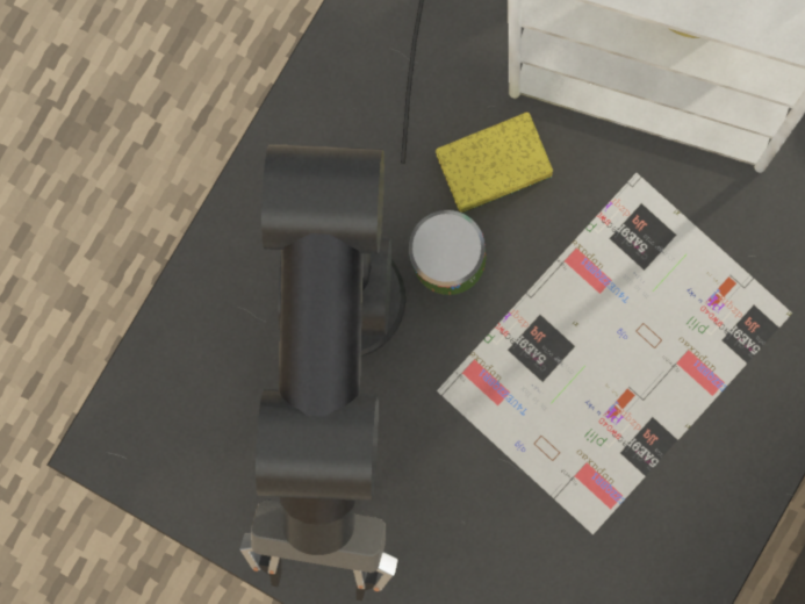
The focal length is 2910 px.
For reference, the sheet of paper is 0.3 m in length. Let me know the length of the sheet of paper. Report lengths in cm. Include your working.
Actual size ~ 30.0 cm, as given
So the length is 30.0 cm.
